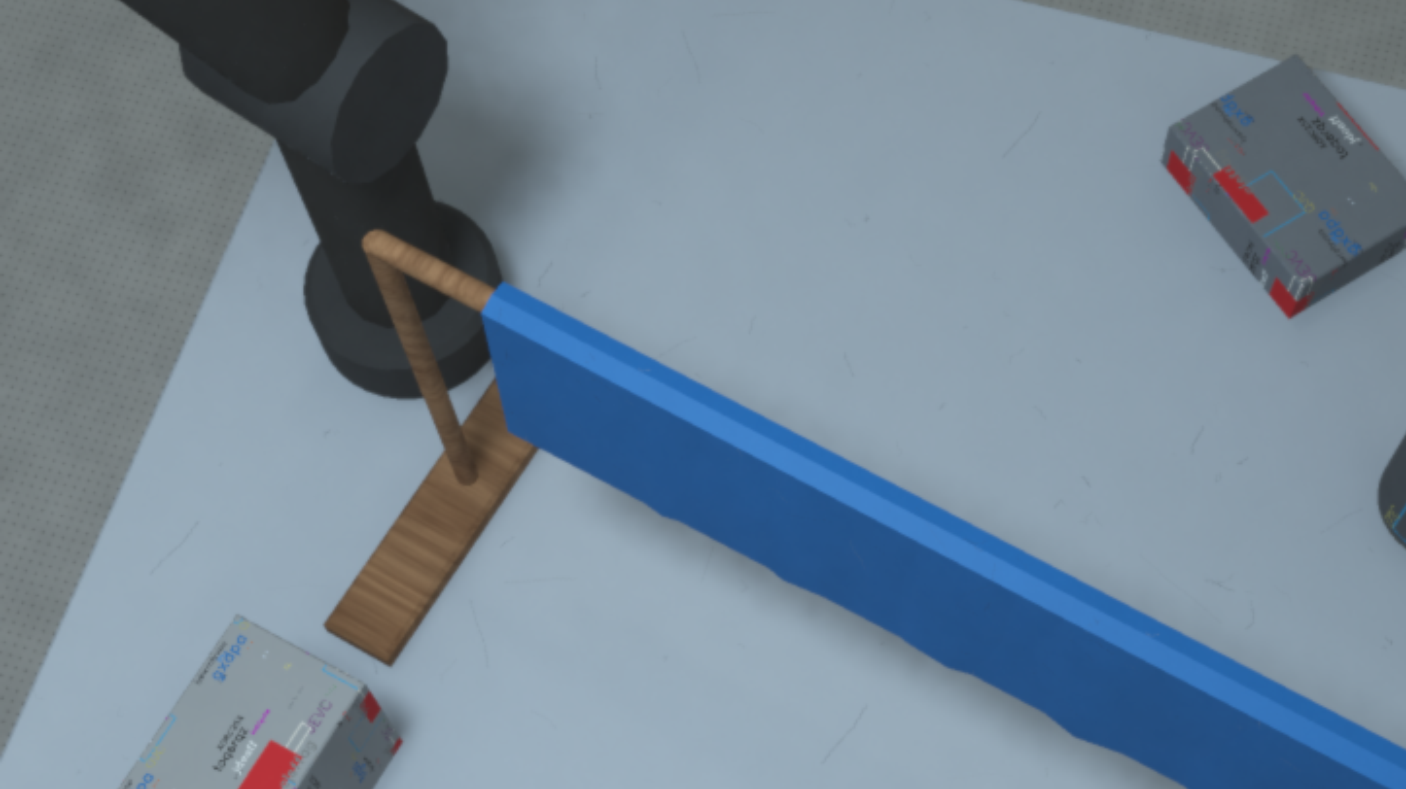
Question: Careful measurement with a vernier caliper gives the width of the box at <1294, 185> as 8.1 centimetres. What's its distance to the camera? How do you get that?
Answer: Actual size = 8.1 cm (given)
Endpoints: (1223, 97), (1366, 272)
Size in pixels = √((1366 − 1223)² + (272 − 97)²) = 226 px
Focal length ≈ 2140 px
Distance from the camera = focal length × actual size ÷ size in pixels = 2140 × 8.1 ÷ 226 = 76.7 cm
